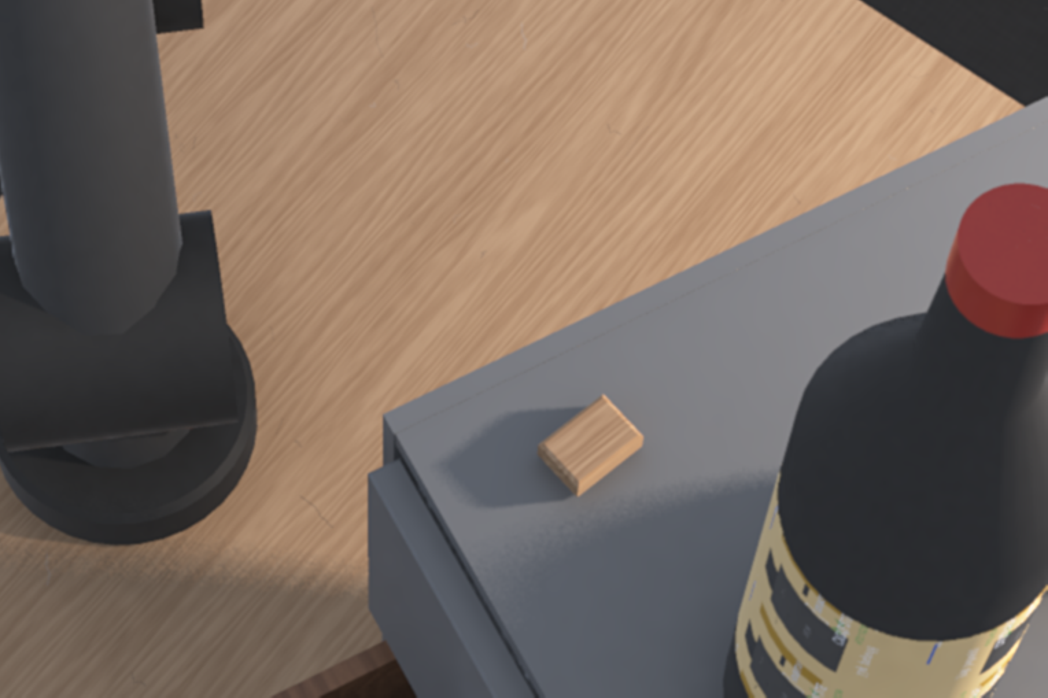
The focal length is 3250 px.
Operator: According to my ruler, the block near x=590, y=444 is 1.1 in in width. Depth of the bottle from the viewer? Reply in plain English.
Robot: The depth is 30.7 in.
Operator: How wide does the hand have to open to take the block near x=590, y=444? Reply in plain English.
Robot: You said it's 1.1 in.
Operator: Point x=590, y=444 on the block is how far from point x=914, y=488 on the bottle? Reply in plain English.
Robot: 9.2 in
